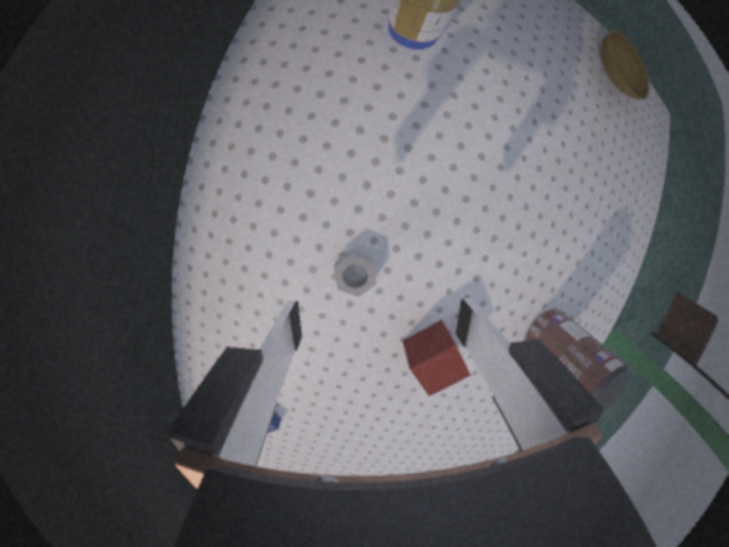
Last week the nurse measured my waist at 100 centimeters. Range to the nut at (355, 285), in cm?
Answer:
21.5 centimeters
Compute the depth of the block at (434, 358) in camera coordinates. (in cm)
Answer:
20.2 centimeters
